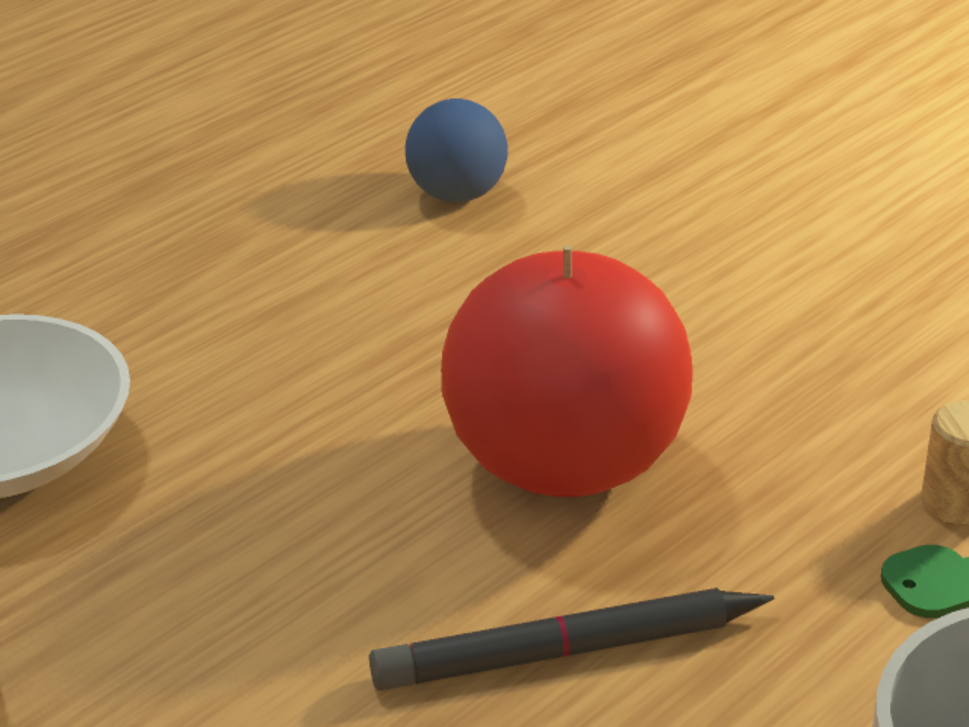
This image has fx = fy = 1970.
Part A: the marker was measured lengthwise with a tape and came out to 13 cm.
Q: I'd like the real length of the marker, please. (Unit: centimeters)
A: 13 cm
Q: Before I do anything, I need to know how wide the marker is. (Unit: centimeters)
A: 1.2 cm
